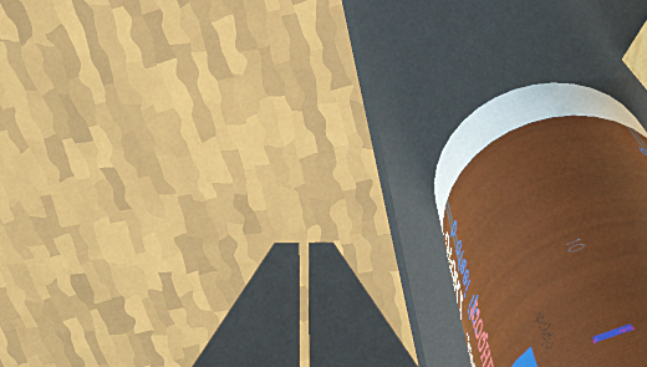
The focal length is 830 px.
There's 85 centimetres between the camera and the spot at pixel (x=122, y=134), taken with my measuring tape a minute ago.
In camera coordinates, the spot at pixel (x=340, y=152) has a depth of 86 centimetres.
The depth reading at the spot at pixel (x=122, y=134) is 85 centimetres.
